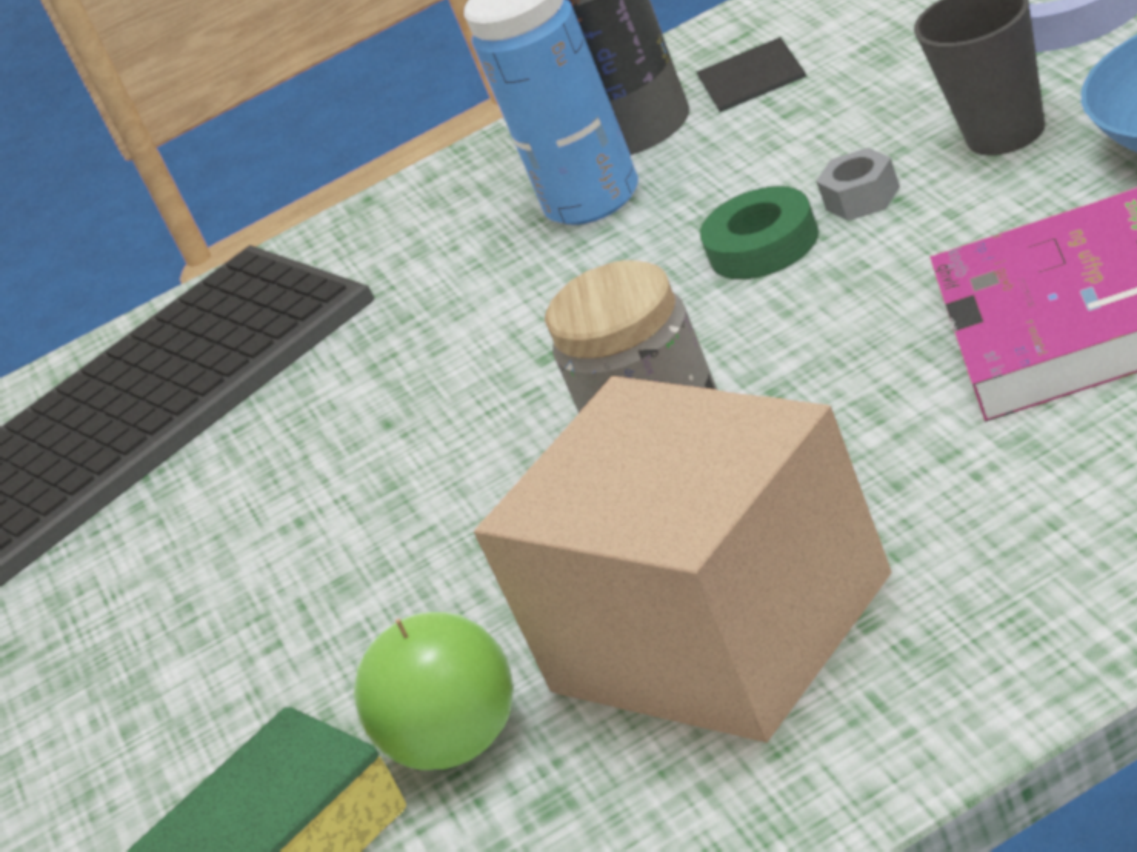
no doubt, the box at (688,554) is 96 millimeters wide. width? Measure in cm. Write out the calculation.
Actual span = 9.6 cm, as given
There's nothing to calculate: the width is 9.6 cm.
